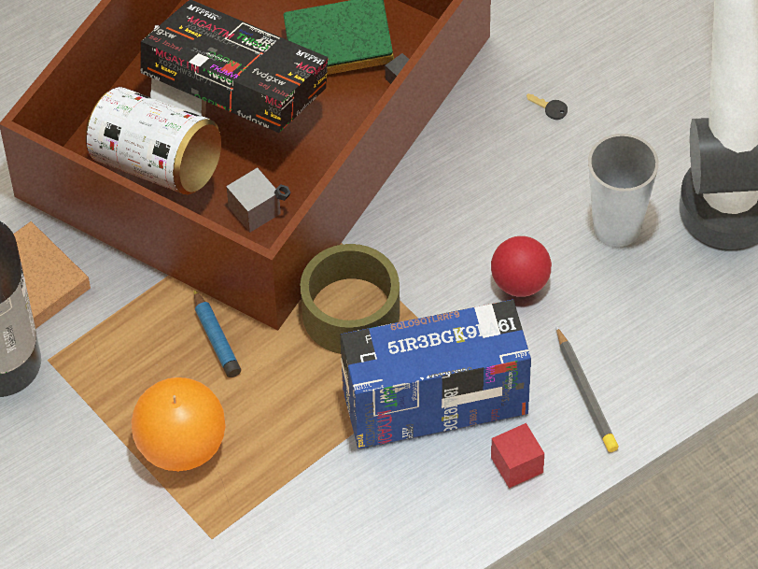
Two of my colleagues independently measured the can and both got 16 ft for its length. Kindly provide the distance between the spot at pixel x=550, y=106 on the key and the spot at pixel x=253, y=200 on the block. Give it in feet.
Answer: 1 ft
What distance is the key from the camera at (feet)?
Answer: 9.1 ft
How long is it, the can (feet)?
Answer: That 16 ft doesn't fit this picture. I'd estimate 0.4 ft.
